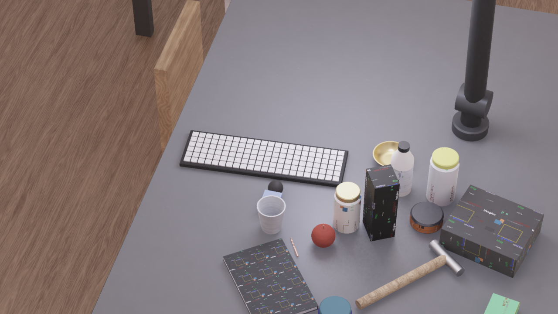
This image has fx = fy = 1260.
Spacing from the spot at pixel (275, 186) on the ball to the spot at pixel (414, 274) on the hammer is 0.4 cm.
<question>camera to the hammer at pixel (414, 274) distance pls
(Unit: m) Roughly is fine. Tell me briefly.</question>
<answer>Depth: 3.1 m.</answer>
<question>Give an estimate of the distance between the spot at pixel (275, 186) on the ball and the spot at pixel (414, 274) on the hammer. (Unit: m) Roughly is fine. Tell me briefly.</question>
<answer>0.4 cm can't be right. It looks like about 0.4 m.</answer>
